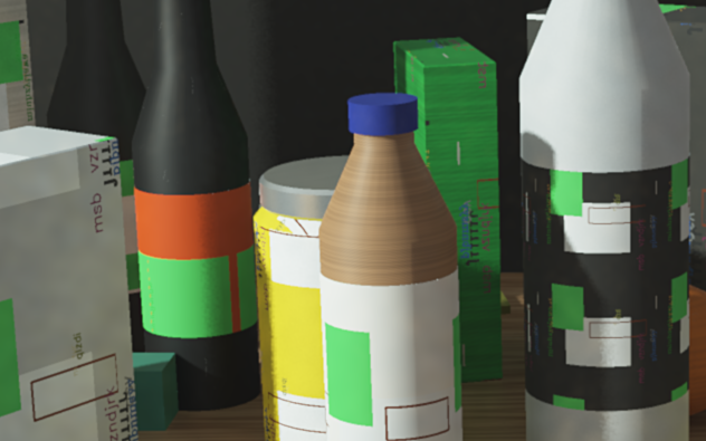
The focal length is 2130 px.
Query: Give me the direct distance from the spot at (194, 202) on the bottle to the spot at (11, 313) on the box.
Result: approximately 15.8cm
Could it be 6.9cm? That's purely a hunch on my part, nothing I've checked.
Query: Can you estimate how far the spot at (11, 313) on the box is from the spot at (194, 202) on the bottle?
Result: approximately 15.8cm
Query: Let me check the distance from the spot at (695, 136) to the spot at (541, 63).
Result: approximately 17.8cm
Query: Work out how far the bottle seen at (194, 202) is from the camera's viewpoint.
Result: approximately 107.9cm
